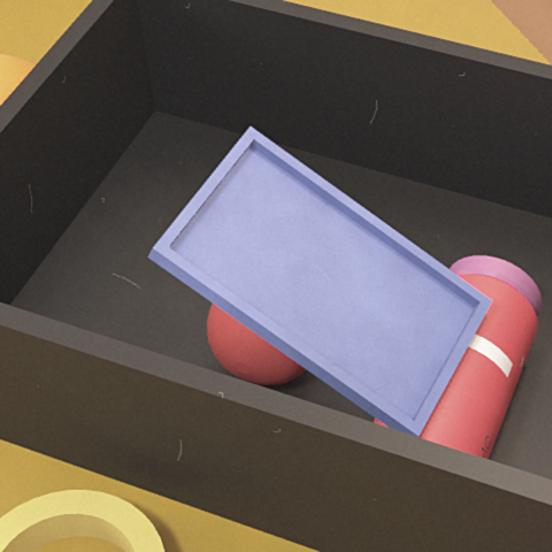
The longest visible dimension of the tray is 16.5 centimetres.
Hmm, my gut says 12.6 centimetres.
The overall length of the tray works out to 16.5 centimetres.
